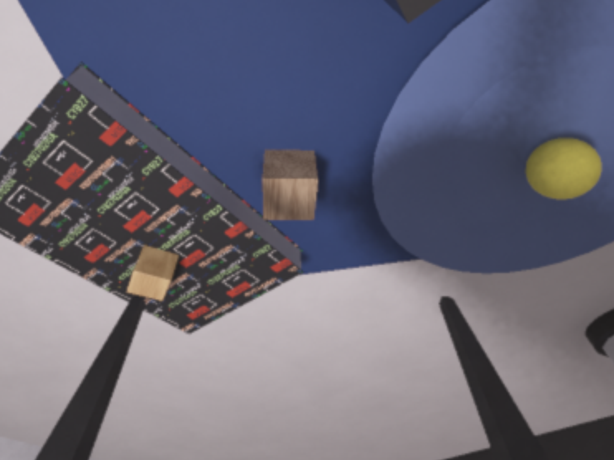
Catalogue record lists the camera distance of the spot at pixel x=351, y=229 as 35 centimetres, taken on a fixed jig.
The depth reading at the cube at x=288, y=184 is 26.1 centimetres.
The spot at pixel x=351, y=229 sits 35 centimetres from the camera.
